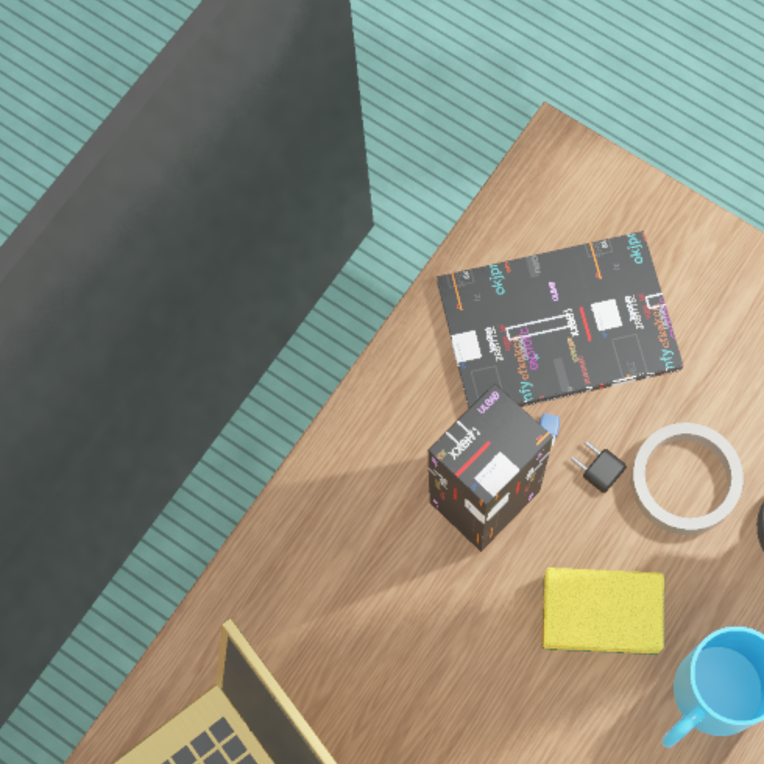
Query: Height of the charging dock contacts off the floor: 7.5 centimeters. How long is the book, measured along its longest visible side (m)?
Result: Approx. 0.2 m.
